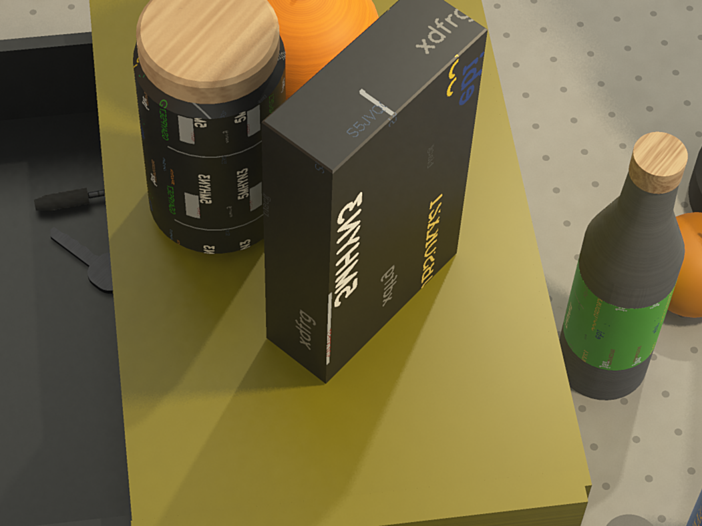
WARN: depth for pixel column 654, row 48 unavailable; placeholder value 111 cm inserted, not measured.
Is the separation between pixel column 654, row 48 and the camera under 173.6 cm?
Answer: yes
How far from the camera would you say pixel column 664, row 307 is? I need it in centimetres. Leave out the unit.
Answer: 112.9
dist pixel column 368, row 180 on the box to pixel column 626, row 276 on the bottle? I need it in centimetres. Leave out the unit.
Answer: 36.8
